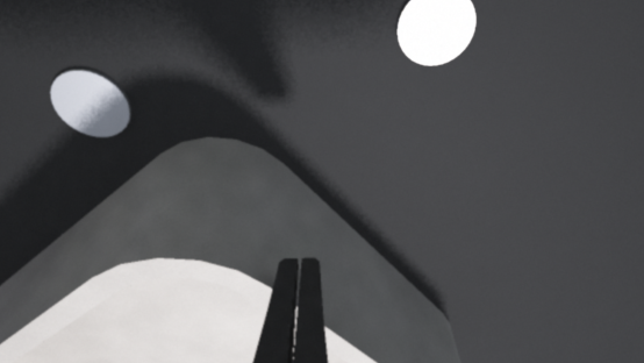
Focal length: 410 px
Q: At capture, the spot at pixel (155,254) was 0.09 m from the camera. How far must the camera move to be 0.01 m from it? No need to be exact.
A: 0.08 m
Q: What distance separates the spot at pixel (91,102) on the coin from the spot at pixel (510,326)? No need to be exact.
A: Approx. 0.19 m
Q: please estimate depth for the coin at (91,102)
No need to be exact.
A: Approx. 0.12 m
